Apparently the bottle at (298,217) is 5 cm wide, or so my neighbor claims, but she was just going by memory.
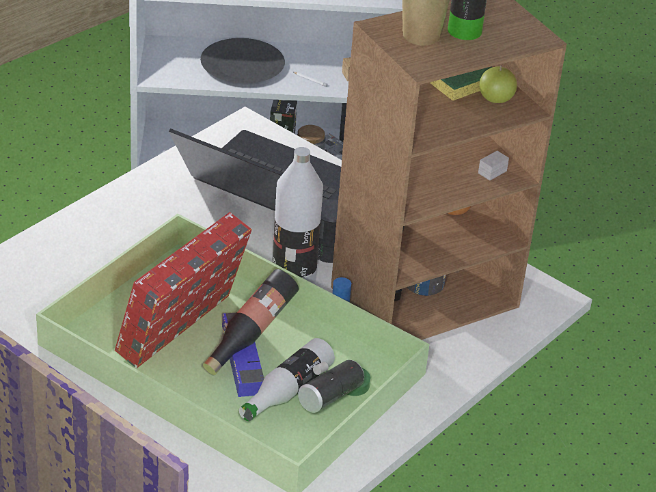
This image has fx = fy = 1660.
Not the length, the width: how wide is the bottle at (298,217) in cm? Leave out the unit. 9
